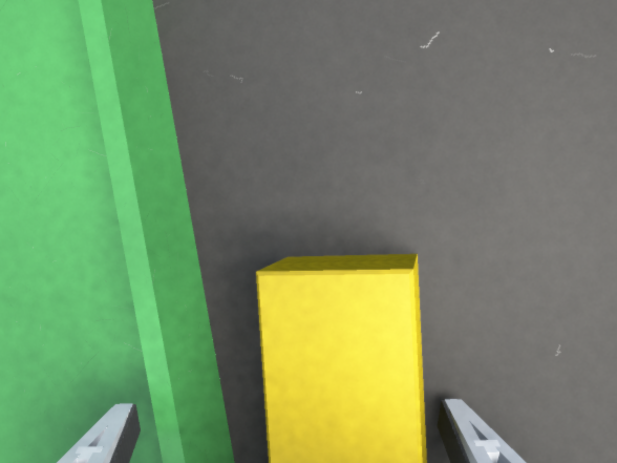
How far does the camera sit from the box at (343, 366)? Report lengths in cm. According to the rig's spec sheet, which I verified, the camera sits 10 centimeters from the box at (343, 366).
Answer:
10 cm
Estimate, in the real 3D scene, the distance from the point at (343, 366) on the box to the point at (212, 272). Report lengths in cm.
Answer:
5.1 cm
